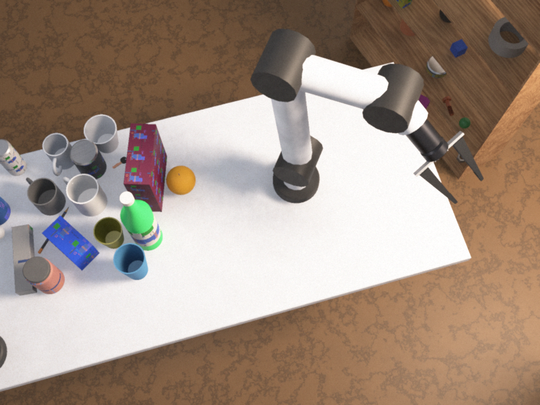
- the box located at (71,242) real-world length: 0.14 metres.
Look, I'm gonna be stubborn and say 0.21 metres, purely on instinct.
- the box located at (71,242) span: 0.14 metres.
